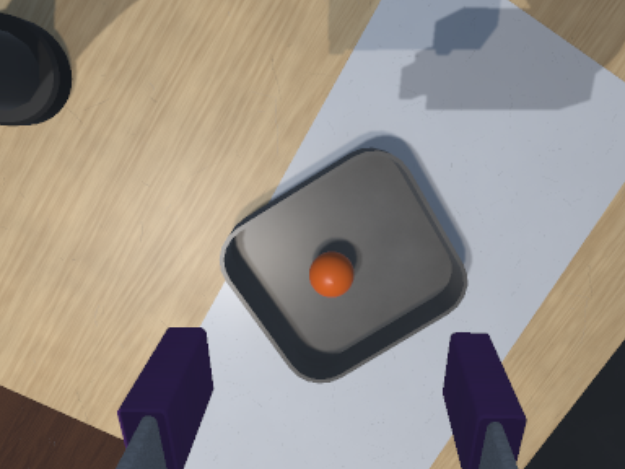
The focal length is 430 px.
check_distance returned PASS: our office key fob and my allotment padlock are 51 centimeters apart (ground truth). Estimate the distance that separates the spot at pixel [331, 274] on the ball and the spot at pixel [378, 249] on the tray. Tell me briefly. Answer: About 6.5 centimeters apart.
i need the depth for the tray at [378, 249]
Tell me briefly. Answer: It's 42.6 centimeters away.
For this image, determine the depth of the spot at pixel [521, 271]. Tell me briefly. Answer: Roughly 43.5 centimeters from the viewpoint.
